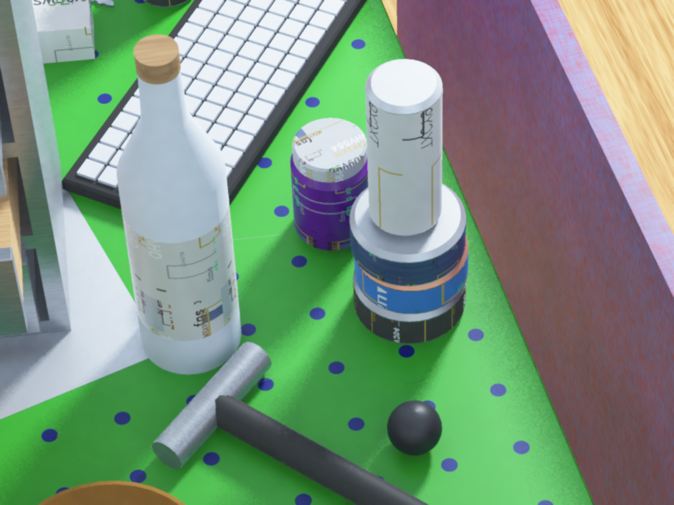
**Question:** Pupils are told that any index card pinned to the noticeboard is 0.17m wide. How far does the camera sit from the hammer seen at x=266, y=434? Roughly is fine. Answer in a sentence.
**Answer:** I'd estimate 1.7m.

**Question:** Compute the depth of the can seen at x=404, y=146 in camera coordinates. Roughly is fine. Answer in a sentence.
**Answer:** It's 1.6m away.

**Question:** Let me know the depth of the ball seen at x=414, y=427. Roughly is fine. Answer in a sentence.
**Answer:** It's about 1.7m away.

